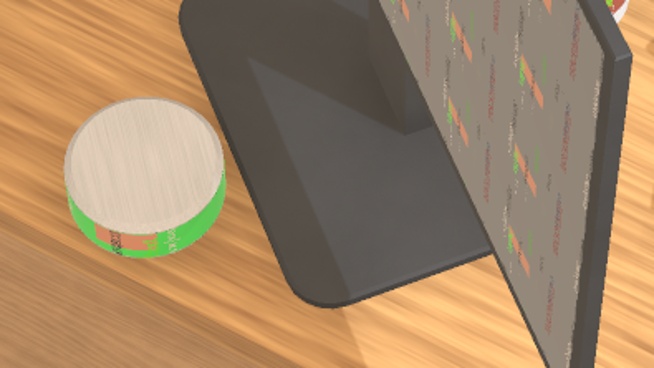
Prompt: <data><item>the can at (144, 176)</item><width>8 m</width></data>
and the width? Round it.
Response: That 8 m doesn't fit this picture. I'd estimate 8 cm.

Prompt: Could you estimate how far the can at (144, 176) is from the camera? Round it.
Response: It's 169 cm away.

